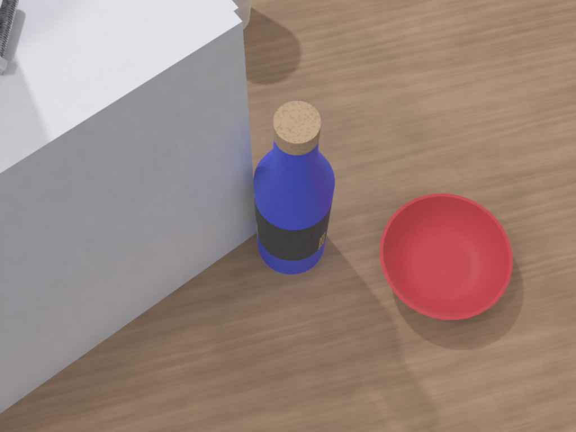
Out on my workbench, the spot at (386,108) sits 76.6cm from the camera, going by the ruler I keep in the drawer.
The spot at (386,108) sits 76.6cm from the camera.
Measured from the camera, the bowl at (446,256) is 70.9cm away.
